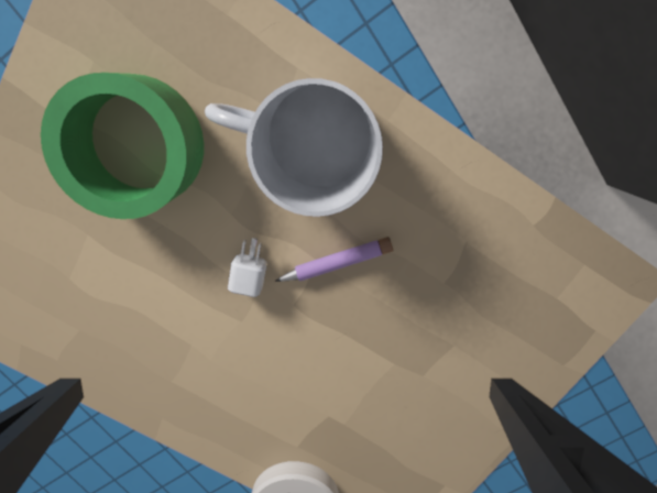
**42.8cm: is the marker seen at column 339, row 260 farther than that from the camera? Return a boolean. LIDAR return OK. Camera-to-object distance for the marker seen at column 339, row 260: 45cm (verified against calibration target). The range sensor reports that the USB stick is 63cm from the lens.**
true

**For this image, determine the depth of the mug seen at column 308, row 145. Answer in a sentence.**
It's 42.8cm away.

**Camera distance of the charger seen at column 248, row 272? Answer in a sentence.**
The camera is 43.9cm from the charger seen at column 248, row 272.

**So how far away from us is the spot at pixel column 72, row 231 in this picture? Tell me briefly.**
46.4cm.

